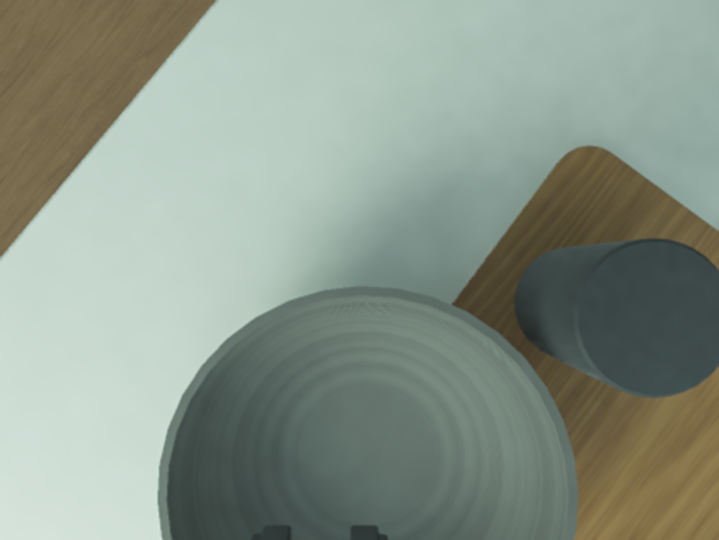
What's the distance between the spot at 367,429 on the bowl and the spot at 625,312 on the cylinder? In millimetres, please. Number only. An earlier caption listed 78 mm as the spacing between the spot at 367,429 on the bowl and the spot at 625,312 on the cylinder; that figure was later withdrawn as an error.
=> 105
